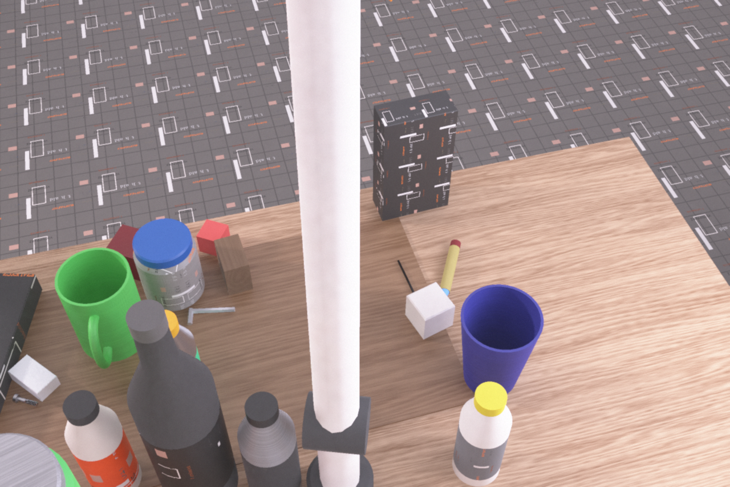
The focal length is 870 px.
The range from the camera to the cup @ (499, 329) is 96.8 centimeters.
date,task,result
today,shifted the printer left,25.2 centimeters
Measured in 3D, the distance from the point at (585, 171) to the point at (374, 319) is 38.3 centimeters.
